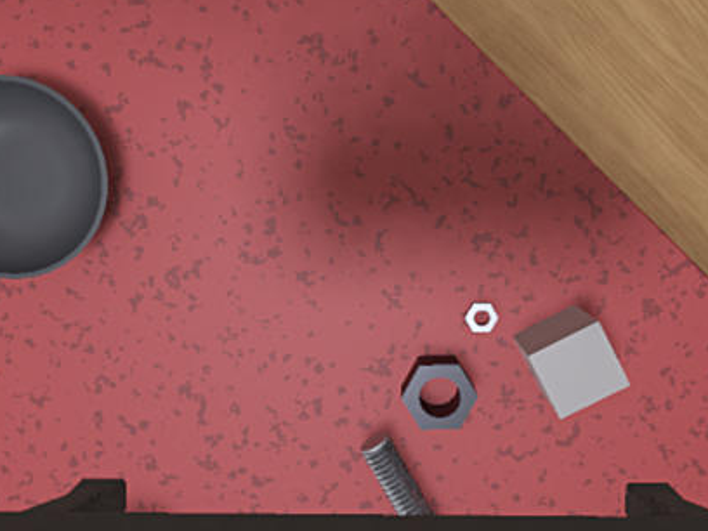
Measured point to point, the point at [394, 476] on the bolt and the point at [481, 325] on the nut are 0.1 m apart.
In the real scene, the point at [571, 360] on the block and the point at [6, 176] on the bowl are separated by 0.34 m, point to point.
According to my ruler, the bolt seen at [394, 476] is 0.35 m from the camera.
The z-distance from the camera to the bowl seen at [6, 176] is 0.36 m.
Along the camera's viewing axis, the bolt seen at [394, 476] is 0.35 m out.
